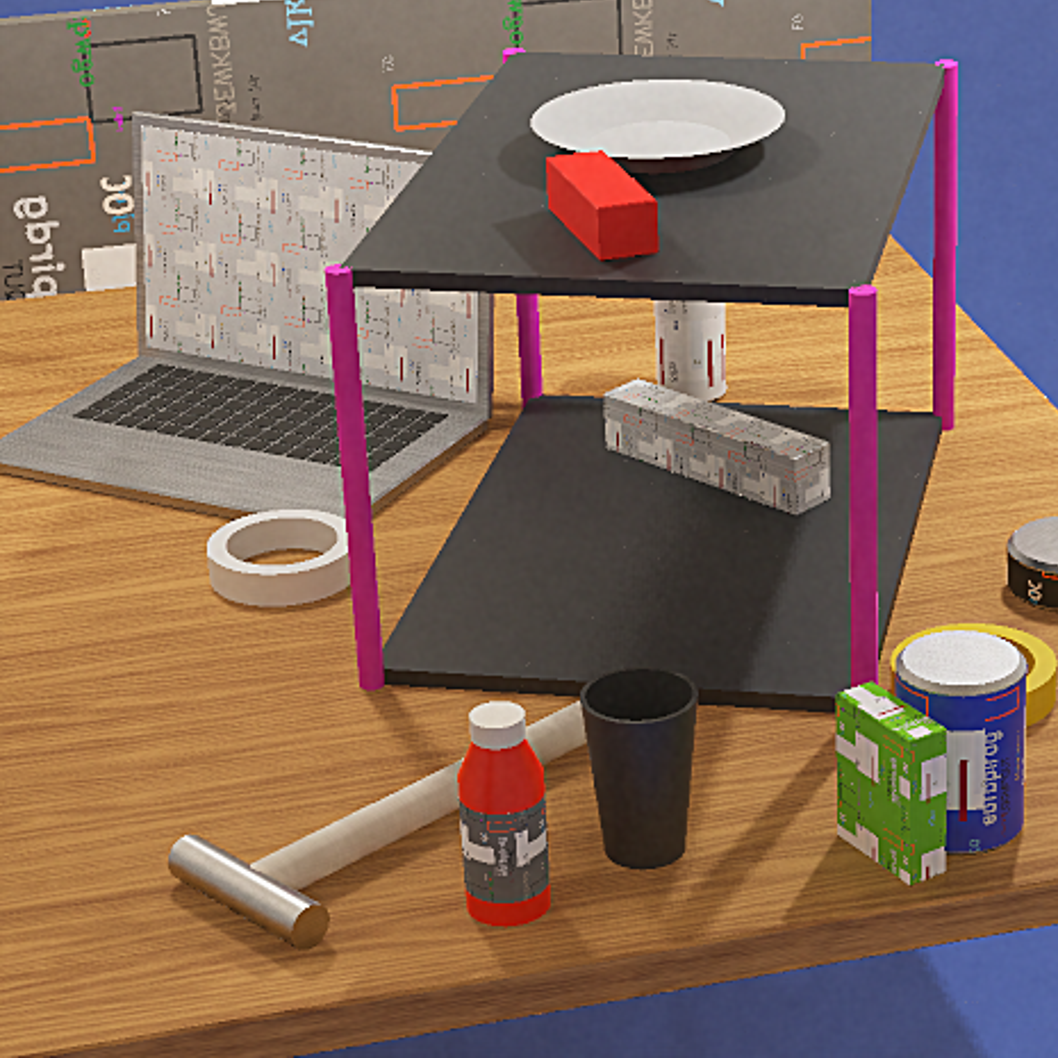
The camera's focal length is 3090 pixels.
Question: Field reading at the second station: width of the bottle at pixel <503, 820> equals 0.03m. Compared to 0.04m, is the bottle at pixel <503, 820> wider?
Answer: no

